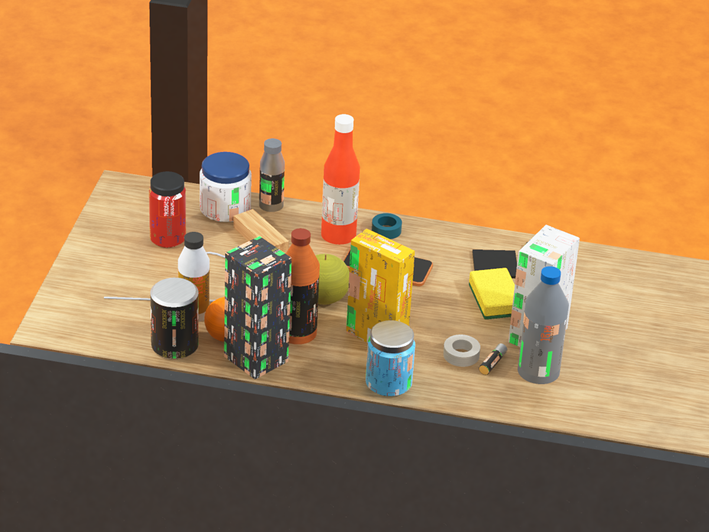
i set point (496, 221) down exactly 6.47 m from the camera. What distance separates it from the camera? 6.47 m.
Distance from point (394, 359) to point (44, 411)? 0.69 m.
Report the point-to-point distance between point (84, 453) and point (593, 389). 1.03 m.
